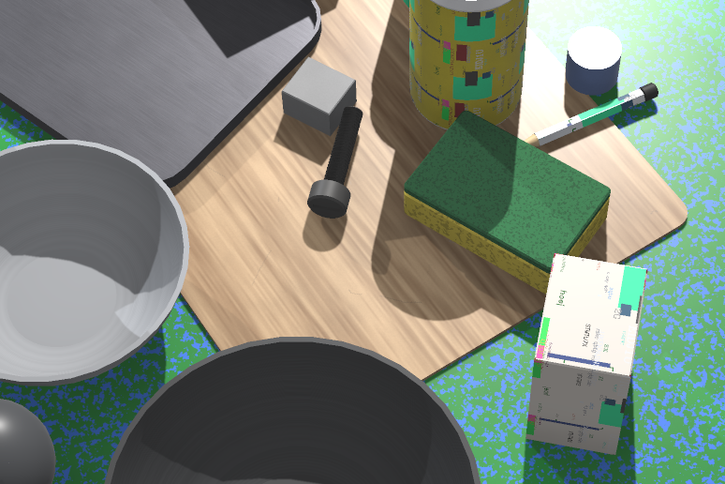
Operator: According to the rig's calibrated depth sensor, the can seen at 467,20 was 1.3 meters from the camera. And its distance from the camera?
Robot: 1.3 meters.
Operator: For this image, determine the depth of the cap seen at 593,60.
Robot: 1.41 meters.
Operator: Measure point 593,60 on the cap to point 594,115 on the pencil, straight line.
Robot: 0.039 meters.
